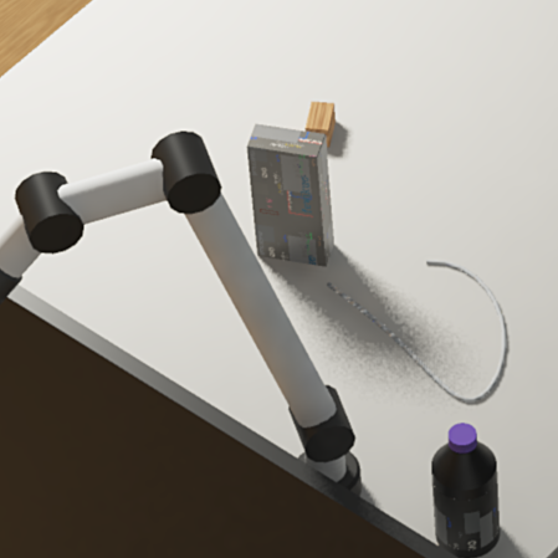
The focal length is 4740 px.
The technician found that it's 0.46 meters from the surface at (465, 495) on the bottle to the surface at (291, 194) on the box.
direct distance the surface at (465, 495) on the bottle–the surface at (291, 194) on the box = 0.46 meters
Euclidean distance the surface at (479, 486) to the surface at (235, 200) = 0.59 meters
